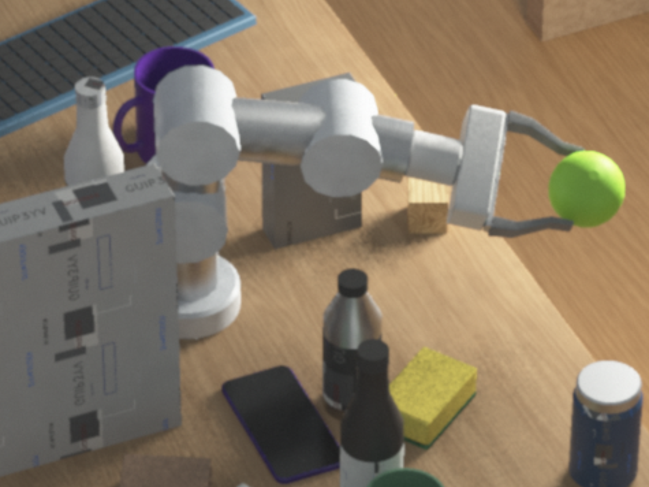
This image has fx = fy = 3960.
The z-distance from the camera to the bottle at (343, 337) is 3.86 metres.
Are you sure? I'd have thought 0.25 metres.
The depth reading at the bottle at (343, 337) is 3.86 metres.
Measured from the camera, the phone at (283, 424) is 3.92 metres away.
